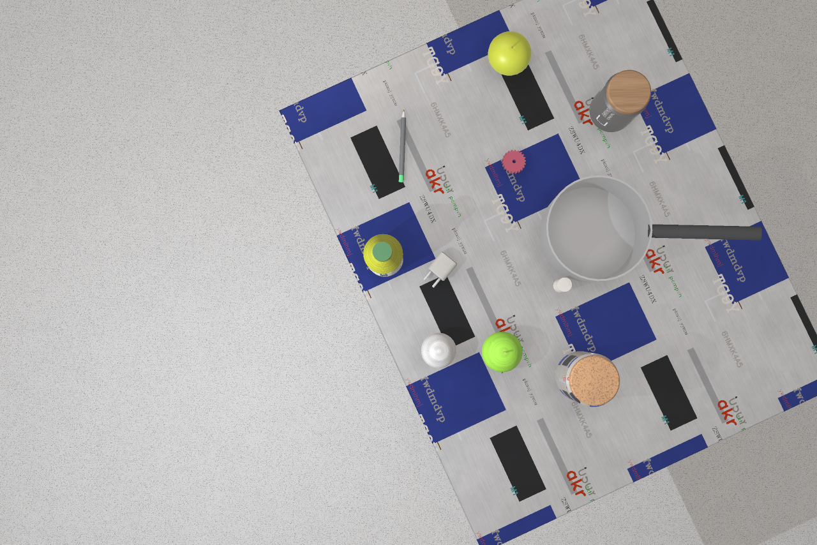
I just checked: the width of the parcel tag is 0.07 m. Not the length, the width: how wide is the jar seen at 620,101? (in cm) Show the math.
Distance ≈ 143.2 cm
Opposite edges: (604, 85), (636, 116)
Size in the image = √((636 - 604)² + (116 - 85)²) = 45 px
Focal length ≈ 910 px
True size = distance × size in the image / focal length = 143.2 × 45 / 910 = 7.1 cm
